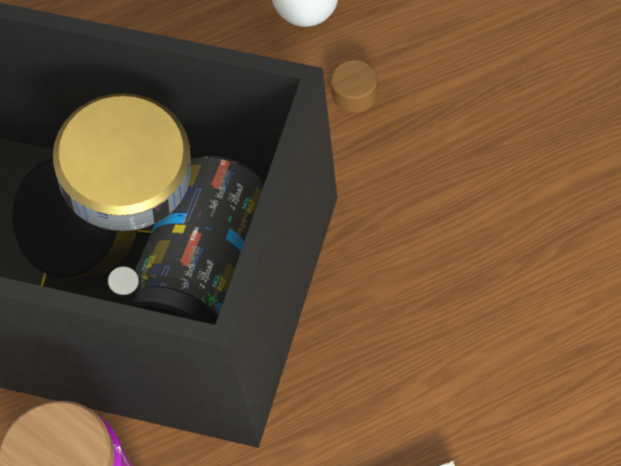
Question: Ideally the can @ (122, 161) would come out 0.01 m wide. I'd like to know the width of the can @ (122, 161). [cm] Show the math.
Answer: Distance from the camera: about 90.2 cm
Edge pixels: (57, 178), (189, 145)
Size in the image = sqrt((189 - 57)^2 + (178 - 145)^2) = 136 px
Focal length: about 1430 px
Physical size = distance from the camera * size in the image / focal length = 90.2 * 136 / 1430 = 8.6 cm
